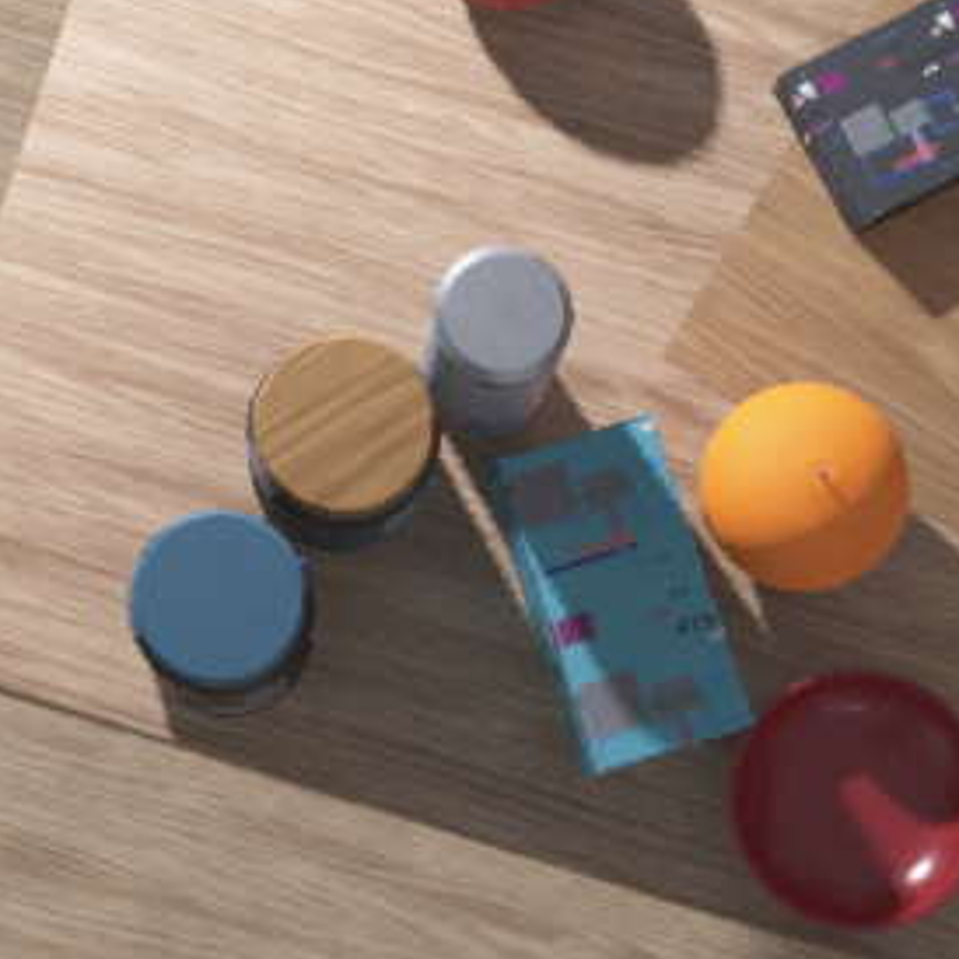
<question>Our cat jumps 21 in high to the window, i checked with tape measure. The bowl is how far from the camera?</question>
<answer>48.1 in</answer>
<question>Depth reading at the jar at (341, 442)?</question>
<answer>44.9 in</answer>
